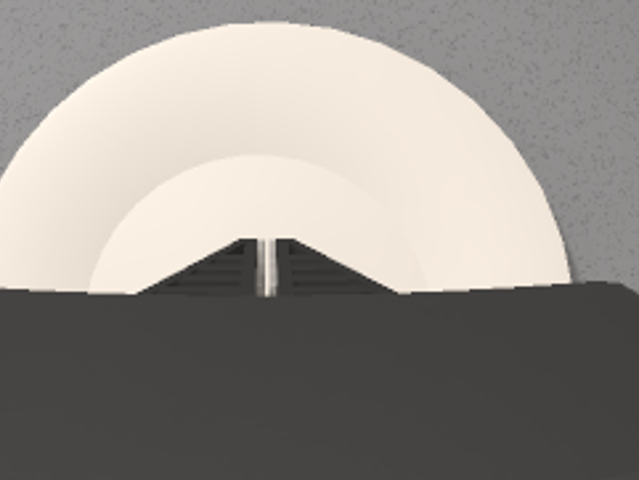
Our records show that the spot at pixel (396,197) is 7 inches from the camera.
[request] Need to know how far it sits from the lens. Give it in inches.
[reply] 7 inches.
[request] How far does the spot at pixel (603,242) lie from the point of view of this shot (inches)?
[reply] About 7 inches.
